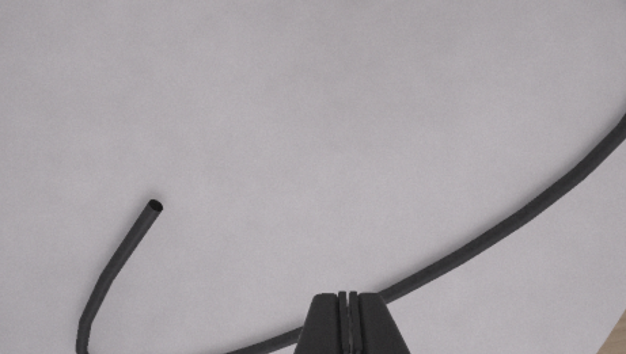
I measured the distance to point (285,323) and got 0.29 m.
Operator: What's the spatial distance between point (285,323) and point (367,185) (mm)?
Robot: 100
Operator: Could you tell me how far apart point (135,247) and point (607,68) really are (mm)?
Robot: 239
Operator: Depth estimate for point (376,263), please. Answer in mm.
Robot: 267
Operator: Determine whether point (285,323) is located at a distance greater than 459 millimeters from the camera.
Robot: No.
